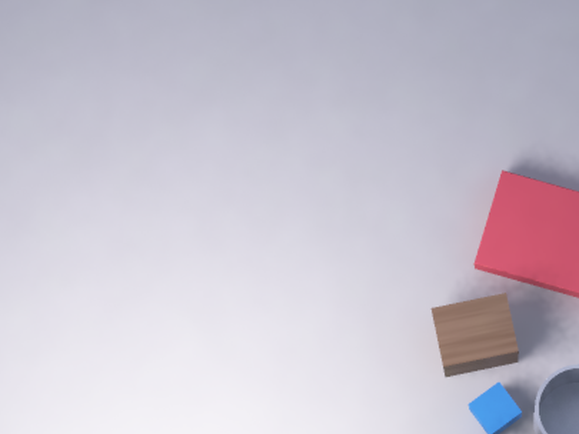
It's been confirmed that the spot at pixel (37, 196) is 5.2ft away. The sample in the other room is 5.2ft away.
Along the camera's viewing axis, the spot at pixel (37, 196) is 5.2ft out.
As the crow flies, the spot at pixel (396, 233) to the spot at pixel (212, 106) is 0.6ft.
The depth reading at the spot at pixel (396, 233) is 5.1ft.
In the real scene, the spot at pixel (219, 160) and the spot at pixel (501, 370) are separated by 0.9ft, point to point.
